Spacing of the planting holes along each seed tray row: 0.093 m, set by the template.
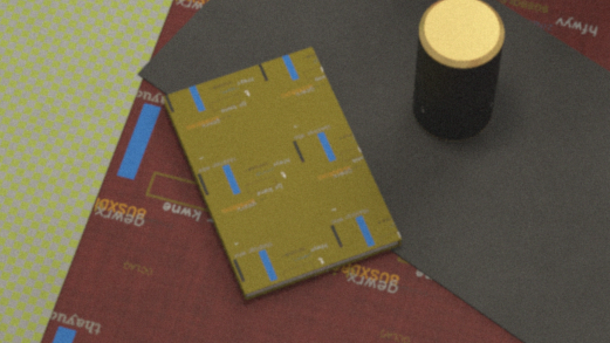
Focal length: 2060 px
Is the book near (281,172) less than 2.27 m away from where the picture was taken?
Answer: yes
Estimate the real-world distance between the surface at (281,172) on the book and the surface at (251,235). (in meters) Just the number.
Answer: 0.06
